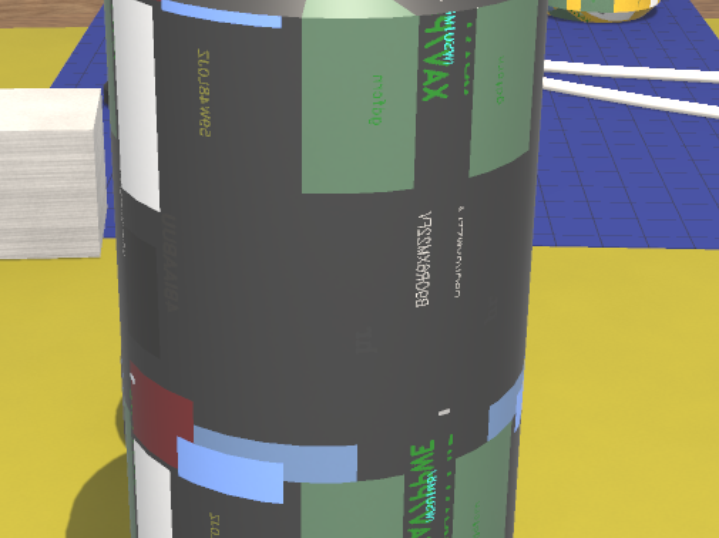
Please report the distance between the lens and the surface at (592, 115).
approx. 54.3 cm

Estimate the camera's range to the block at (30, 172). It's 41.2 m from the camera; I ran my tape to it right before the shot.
It looks closer to 41.2 cm, so I'd double-check that 41.2 m.

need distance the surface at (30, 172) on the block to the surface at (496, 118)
approx. 22.6 cm

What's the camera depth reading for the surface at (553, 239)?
approx. 44 cm

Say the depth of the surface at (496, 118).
approx. 21.2 cm

